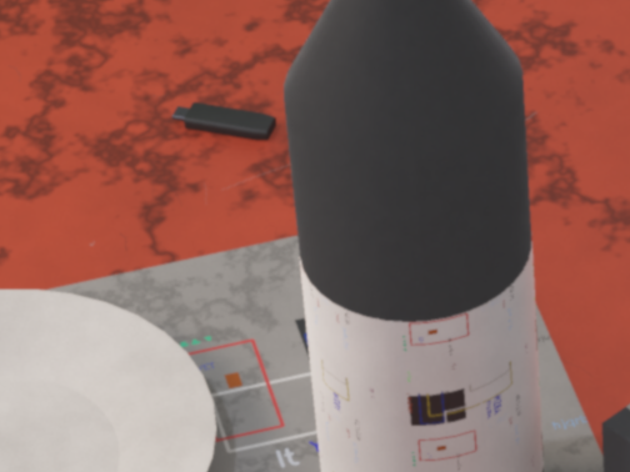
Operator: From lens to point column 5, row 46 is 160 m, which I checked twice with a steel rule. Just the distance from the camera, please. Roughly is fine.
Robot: It looks closer to 1.9 m, so I'd double-check that 160 m.
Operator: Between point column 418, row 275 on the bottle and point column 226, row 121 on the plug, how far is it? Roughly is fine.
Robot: About 0.4 m.
